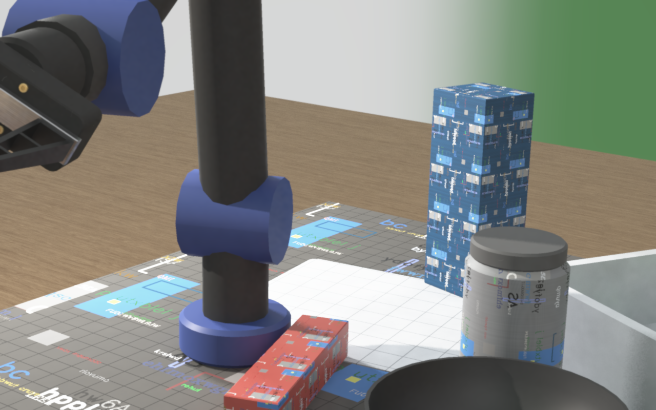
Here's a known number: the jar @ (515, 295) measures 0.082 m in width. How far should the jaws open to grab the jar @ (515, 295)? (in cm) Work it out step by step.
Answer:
Actual size = 8.2 cm, as given
So the width is 8.2 cm.
